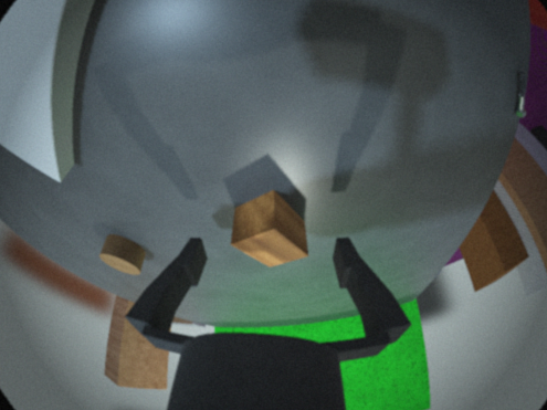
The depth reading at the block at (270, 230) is 12 cm.
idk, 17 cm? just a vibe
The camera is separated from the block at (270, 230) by 12 cm.
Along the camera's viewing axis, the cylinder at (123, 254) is 18.3 cm out.
